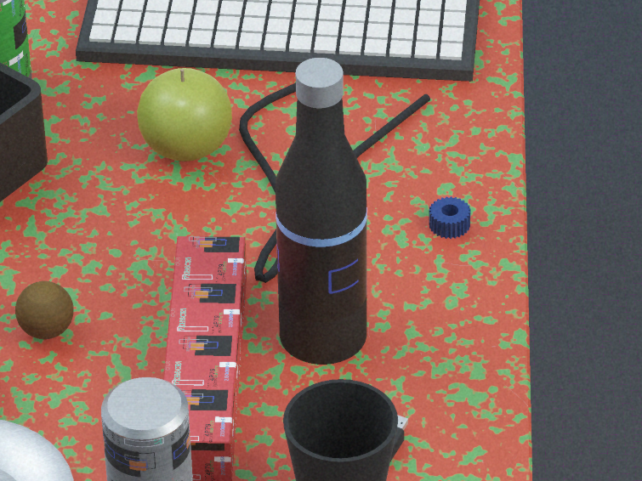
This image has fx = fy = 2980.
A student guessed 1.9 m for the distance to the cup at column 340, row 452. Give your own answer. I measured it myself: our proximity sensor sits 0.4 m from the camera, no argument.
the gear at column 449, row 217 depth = 2.11 m.
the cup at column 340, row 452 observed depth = 1.93 m.
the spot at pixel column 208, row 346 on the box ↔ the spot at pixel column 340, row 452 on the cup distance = 0.12 m.
